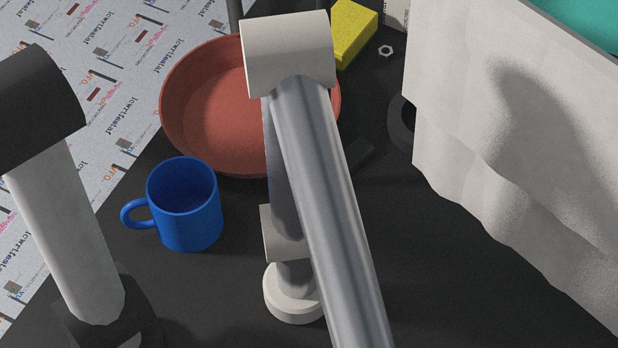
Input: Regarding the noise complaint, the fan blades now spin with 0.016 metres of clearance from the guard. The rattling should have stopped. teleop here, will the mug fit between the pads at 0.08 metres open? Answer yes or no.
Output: No.
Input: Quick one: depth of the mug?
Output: ~1.23 metres.
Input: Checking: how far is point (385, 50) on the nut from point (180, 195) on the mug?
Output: ~0.37 metres.
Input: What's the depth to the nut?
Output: ~1.36 metres.
